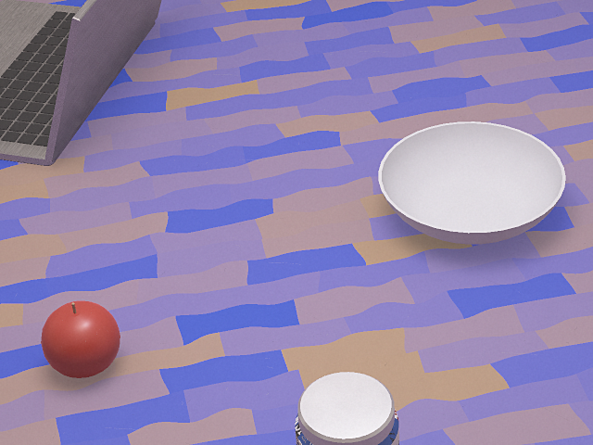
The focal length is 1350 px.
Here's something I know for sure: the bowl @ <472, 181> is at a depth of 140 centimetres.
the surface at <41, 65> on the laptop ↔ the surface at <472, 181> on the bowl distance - 55 centimetres.
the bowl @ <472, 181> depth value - 140 centimetres.
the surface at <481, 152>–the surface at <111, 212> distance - 39 centimetres.
